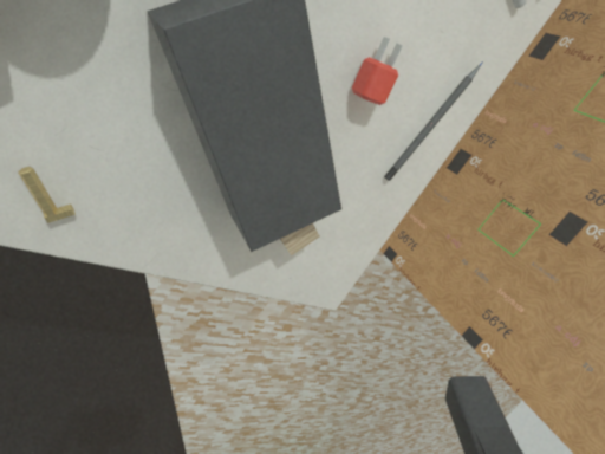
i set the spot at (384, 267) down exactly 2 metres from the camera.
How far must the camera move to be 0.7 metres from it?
1.3 metres
